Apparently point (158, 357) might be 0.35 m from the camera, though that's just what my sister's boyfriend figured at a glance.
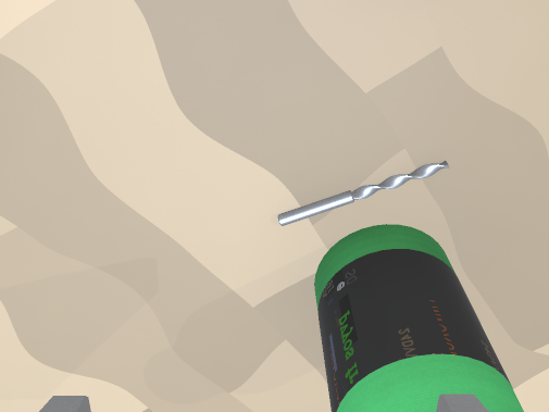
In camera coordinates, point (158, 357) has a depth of 0.226 m.
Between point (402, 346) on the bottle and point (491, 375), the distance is 0.023 m.
